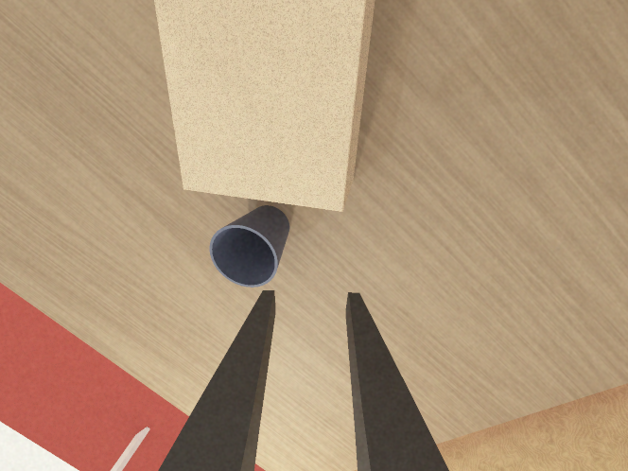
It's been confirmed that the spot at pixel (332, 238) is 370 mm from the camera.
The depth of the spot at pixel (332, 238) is 370 mm.
